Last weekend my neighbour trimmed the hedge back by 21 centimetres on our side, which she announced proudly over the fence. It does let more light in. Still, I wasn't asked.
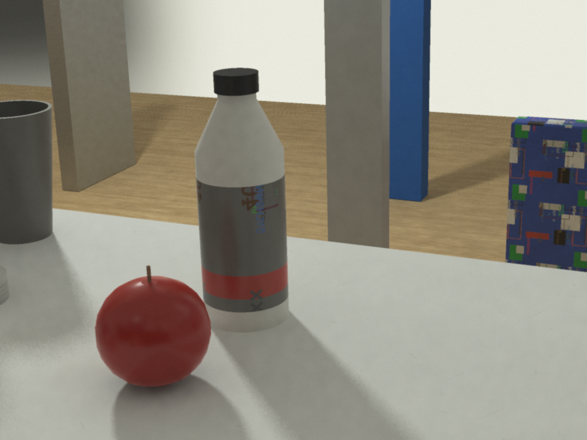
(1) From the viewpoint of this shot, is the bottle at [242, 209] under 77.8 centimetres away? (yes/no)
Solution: Yes.
